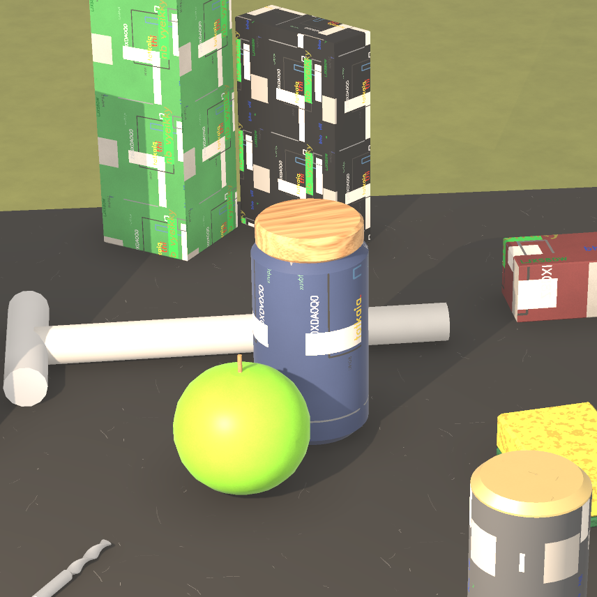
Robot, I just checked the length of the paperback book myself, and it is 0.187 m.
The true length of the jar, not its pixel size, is 0.143 m.
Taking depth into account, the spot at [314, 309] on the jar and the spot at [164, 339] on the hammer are 0.162 m apart.
